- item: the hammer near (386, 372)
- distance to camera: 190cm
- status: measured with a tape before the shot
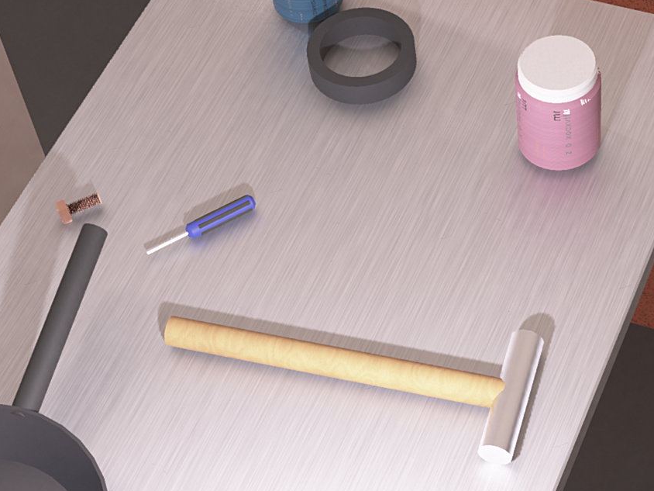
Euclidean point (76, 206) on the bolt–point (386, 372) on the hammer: 46cm
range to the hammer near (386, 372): 190cm
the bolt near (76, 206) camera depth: 211cm
